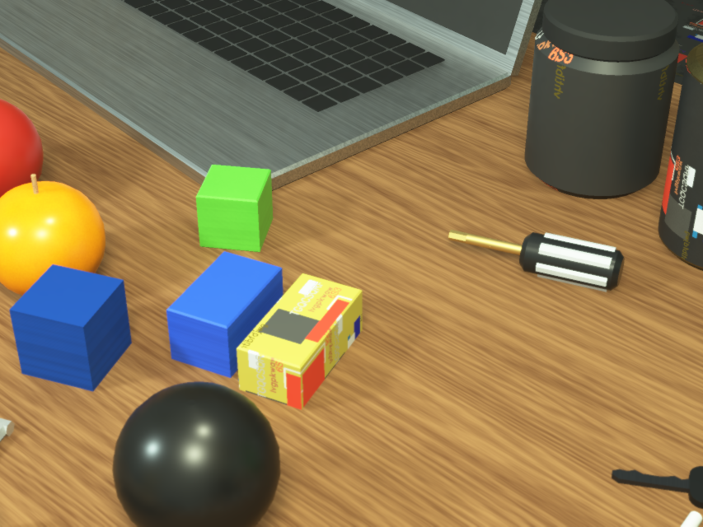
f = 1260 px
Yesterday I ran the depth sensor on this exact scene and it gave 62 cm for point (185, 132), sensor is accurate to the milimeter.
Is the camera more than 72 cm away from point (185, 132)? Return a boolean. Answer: false
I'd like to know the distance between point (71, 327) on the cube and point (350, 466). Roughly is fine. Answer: 11 cm
